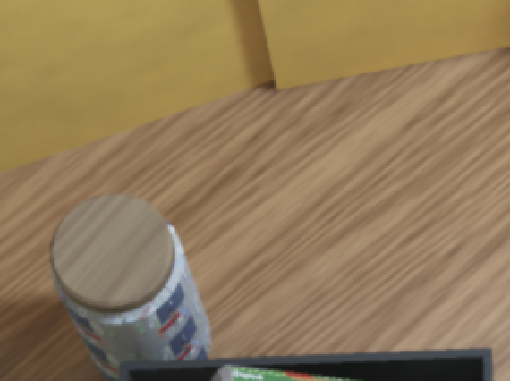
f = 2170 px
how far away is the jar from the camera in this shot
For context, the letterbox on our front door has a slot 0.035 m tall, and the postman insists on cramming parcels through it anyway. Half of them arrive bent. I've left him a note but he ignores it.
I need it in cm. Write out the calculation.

True span ≈ 6.6 cm
Opposite edges: (66, 307), (187, 263)
Span in the image = sqrt((187 - 66)^2 + (307 - 263)^2) = 129 px
Distance = focal length * true span / span in the image = 2170 * 6.6 / 129 = 111.0 cm
